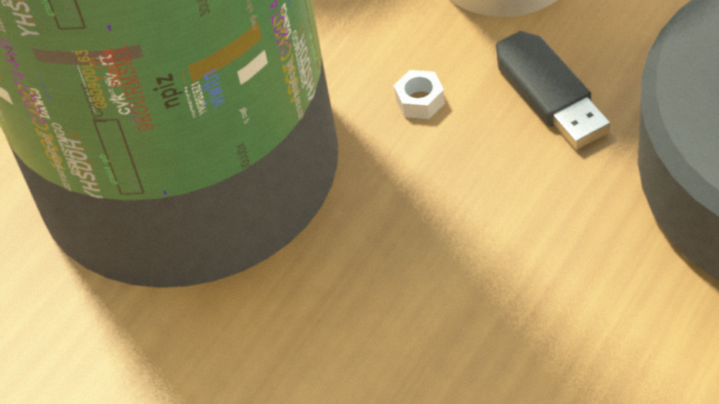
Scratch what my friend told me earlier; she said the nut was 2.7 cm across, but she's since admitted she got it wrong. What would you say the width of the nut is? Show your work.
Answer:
Depth ≈ 45.9 cm
Opposite edges: (399, 104), (440, 84)
Size in pixels = √((440 - 399)² + (104 - 84)²) = 46 px
Focal length ≈ 1560 px
Real size = depth · size in pixels / focal length = 45.9 · 46 / 1560 = 1.4 cm
